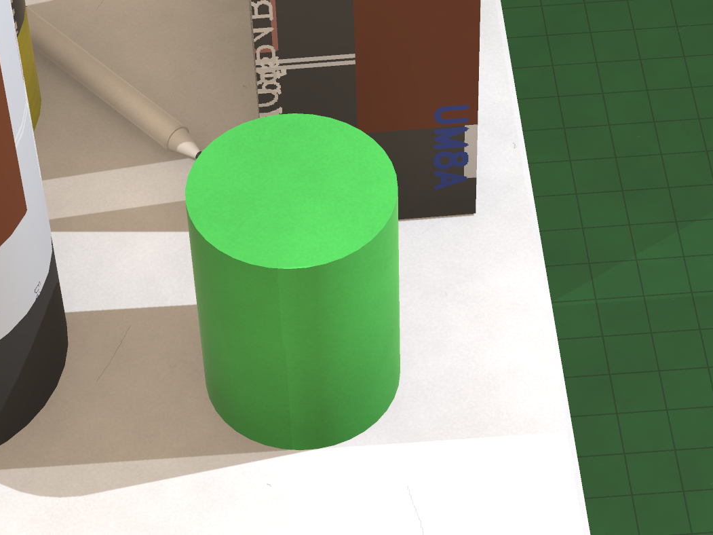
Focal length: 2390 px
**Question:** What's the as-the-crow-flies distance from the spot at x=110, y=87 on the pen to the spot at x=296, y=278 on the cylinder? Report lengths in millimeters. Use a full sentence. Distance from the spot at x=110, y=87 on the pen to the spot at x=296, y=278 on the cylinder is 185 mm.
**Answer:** The segment joining the spot at x=110, y=87 on the pen and the spot at x=296, y=278 on the cylinder has a length of 185 mm.

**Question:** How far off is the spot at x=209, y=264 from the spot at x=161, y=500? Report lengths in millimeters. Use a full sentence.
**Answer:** Measured in 3D, the distance from the spot at x=161, y=500 to the spot at x=209, y=264 is 84 mm.

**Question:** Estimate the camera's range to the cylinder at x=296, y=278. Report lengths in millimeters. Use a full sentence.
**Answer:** The depth of the cylinder at x=296, y=278 is 691 mm.

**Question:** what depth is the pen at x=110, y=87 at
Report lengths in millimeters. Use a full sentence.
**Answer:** The scene depth at the pen at x=110, y=87 is 848 mm.

